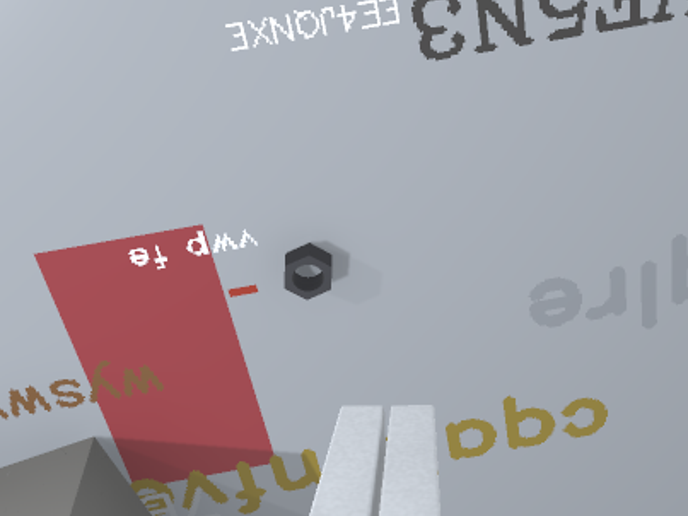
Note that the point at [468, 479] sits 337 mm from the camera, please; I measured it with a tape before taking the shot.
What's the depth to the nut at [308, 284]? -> 281 mm
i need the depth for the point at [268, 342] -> 298 mm
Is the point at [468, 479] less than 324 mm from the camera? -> no
